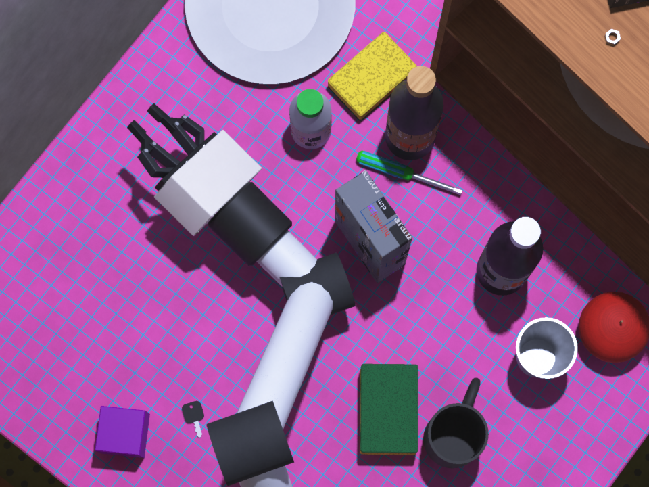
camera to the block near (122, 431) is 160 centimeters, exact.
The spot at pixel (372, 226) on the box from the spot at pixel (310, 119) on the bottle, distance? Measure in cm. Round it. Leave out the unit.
15
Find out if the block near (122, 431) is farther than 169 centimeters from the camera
no
